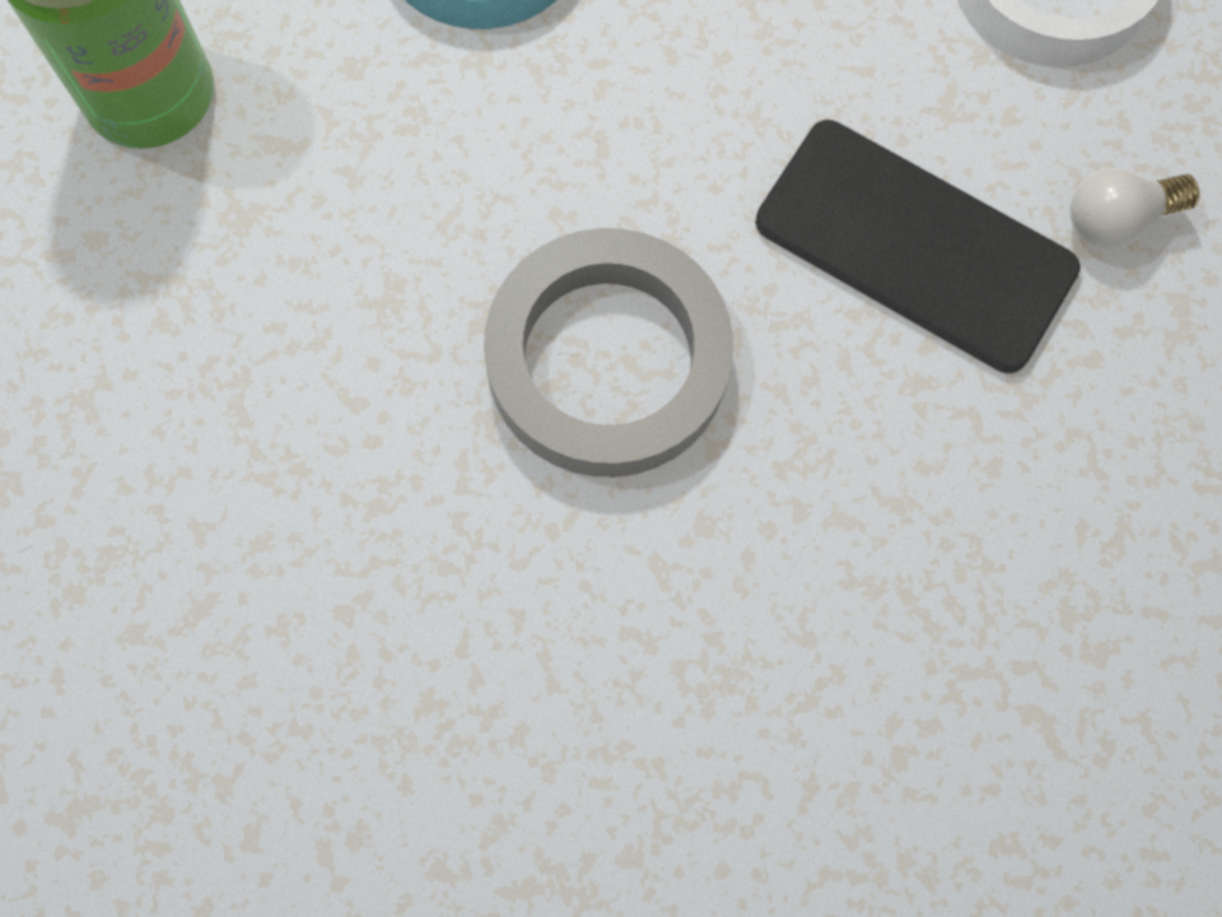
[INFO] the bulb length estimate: 51 millimeters
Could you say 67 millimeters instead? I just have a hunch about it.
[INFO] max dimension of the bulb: 51 millimeters
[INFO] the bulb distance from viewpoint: 621 millimeters
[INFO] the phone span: 141 millimeters
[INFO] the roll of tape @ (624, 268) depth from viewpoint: 628 millimeters
